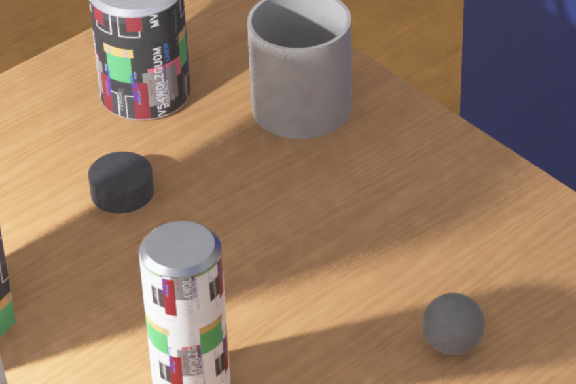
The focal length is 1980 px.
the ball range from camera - 1.34 metres
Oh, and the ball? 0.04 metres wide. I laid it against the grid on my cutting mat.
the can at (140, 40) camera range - 1.46 metres
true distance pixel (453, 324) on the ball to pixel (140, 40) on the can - 0.34 metres
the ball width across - 0.04 metres
